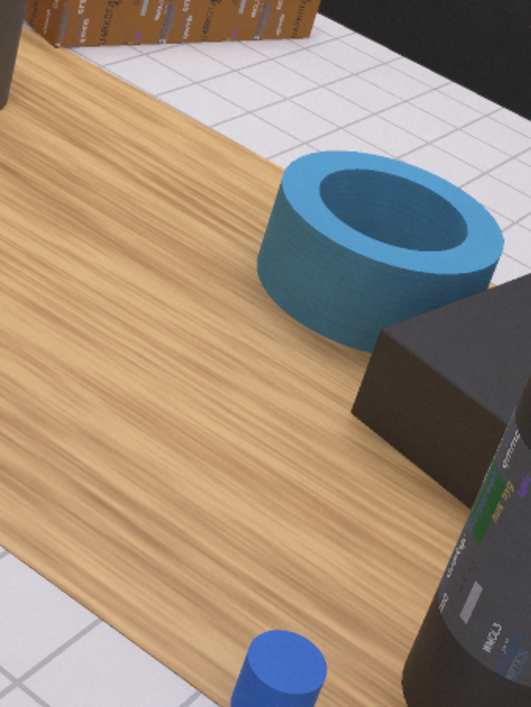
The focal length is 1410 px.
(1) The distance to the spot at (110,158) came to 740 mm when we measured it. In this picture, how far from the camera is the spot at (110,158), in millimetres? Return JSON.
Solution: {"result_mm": 740}
